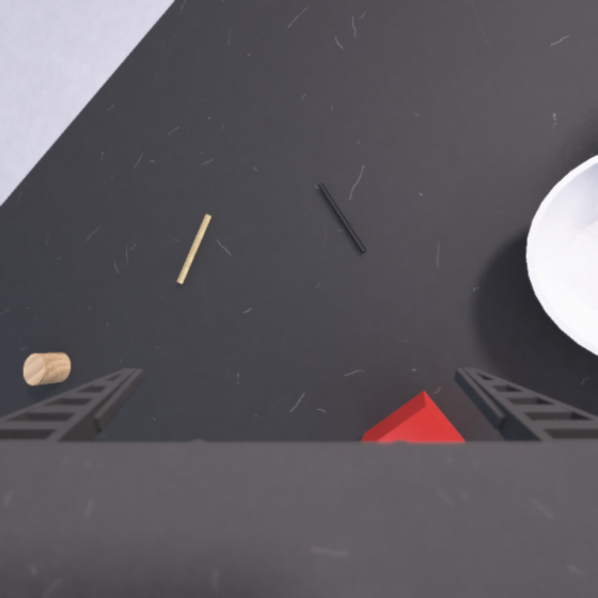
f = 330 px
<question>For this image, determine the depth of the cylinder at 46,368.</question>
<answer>28.4 cm.</answer>
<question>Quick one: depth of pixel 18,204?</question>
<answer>36.1 cm.</answer>
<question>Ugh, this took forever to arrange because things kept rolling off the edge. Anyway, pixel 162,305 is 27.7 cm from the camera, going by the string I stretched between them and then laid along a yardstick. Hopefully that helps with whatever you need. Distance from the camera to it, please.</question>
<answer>27.7 cm.</answer>
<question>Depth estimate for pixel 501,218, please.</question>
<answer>19.9 cm.</answer>
